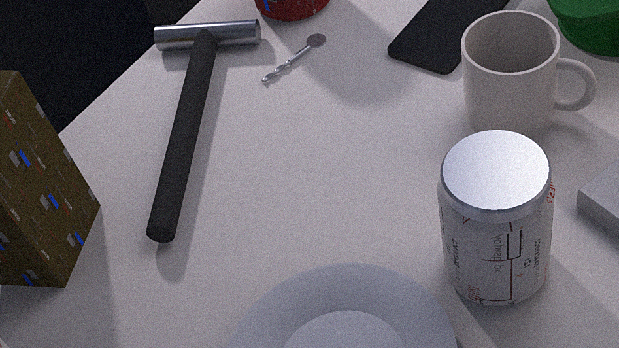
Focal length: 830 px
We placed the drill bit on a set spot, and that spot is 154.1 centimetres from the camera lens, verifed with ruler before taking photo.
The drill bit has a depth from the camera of 154.1 centimetres.
